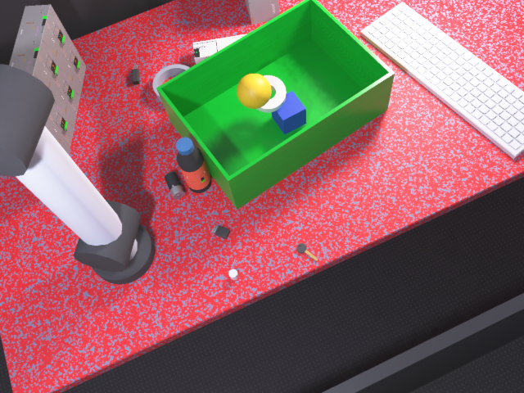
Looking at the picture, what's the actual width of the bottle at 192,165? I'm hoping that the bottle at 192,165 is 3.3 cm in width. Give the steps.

Distance ≈ 101.3 cm
Endpoints: (181, 169), (204, 160)
Apparent span = sqrt((204 - 181)^2 + (169 - 160)^2) = 25 px
Focal length ≈ 550 px
Real span = distance * apparent span / focal length = 101.3 * 25 / 550 = 4.6 cm
